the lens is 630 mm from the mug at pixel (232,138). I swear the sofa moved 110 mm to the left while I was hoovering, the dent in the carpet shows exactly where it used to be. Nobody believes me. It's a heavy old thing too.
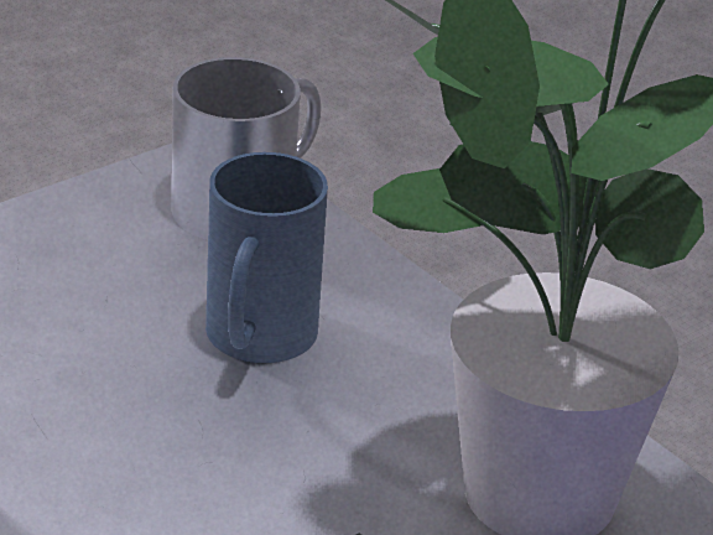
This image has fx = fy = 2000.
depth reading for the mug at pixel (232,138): 630 mm
